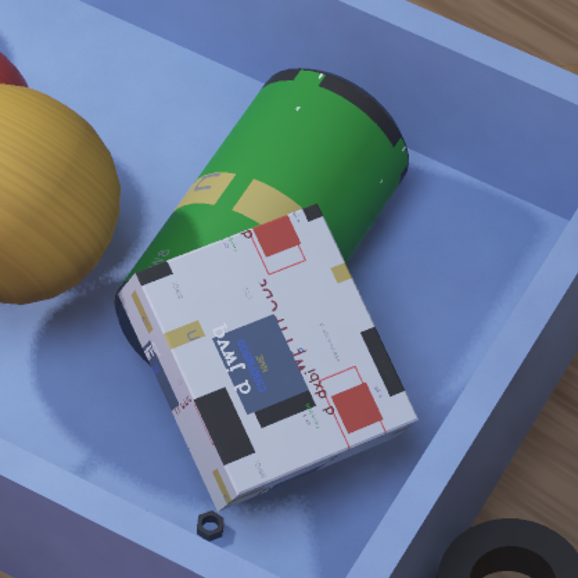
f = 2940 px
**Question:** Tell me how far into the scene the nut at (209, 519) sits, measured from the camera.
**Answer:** 43.4 in.

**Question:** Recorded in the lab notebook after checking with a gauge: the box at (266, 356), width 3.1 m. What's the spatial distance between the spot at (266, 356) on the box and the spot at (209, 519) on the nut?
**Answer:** 3.3 in.

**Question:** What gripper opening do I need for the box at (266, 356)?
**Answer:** I think there's been a mix-up: it looks like 3.1 in, not 3.1 m.

